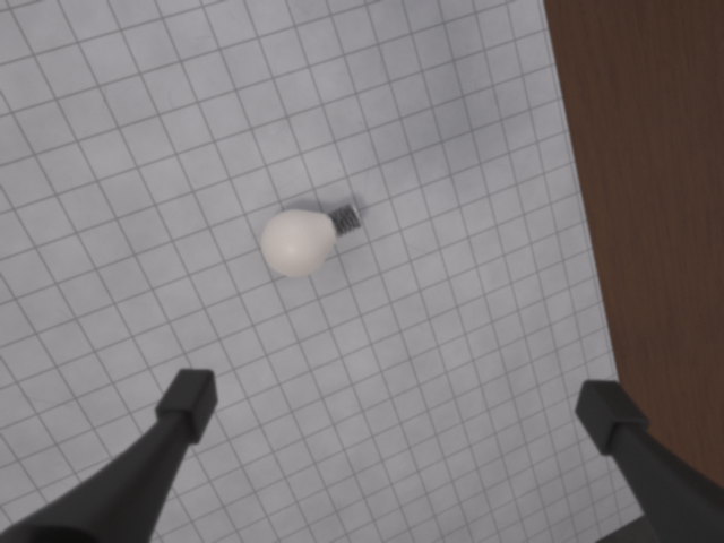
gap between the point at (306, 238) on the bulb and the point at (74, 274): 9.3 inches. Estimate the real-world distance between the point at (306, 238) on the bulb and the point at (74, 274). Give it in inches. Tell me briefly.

9.3 inches, as you mentioned.

